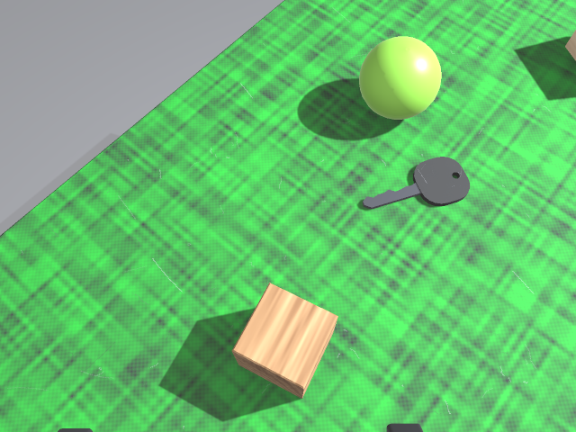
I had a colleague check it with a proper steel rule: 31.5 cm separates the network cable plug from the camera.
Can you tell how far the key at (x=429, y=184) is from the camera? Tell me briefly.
Somewhere near 26.5 cm.
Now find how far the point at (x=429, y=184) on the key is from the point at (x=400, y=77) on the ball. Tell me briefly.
It's about 5.7 cm.
